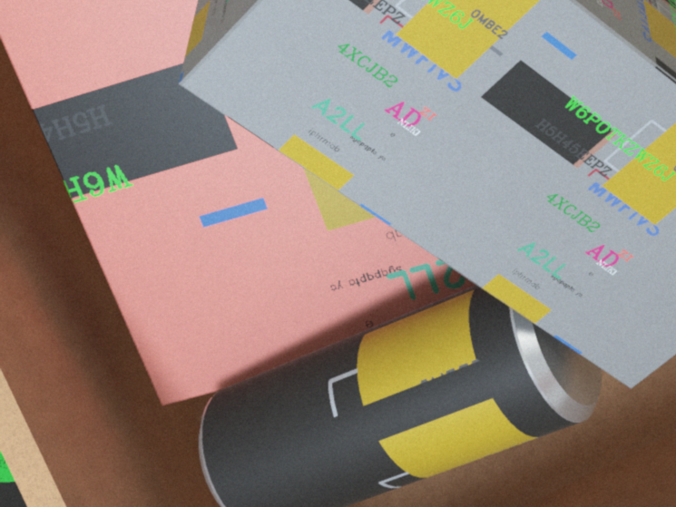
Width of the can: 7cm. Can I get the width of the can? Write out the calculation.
Actual size ~ 7.0 cm (as stated)
So the width is 7.0 cm.
